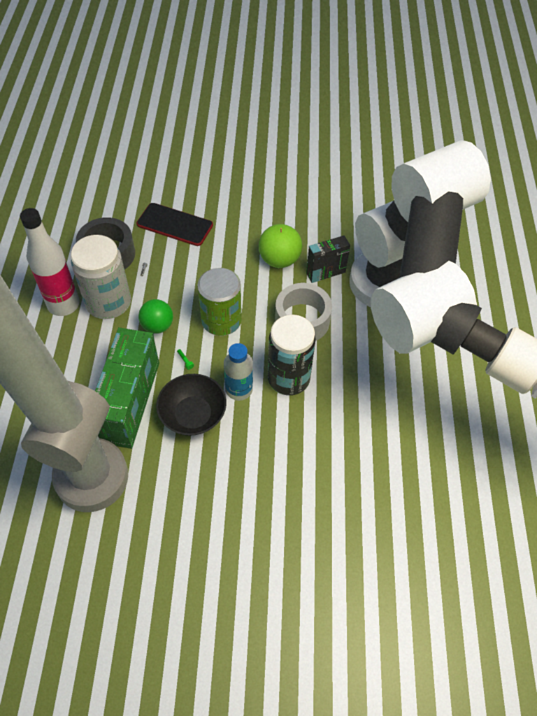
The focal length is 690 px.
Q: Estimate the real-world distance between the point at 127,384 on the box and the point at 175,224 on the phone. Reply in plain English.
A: Straight line: 0.438m.
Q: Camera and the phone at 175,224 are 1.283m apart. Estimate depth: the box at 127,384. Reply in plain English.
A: That's 1.002m.
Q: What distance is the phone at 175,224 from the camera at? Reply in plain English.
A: The camera is 1.283m from the phone at 175,224.
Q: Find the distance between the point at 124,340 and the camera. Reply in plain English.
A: Depth: 1.043m.
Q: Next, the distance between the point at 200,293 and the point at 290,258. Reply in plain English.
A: Straight line: 0.198m.
